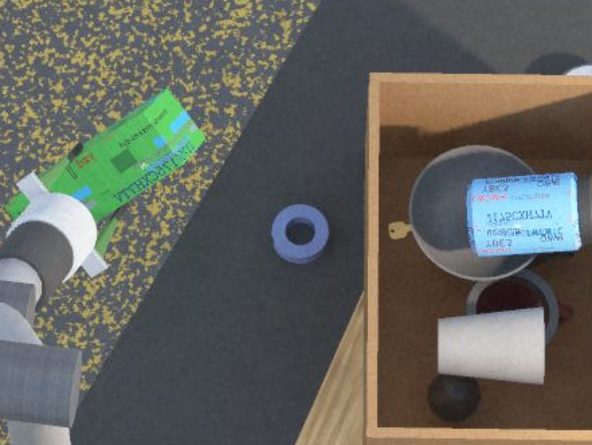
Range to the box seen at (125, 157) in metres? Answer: 3.36
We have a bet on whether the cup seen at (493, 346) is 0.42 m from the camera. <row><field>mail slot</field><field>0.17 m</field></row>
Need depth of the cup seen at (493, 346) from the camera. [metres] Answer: 3.3
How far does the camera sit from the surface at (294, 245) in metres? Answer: 3.52
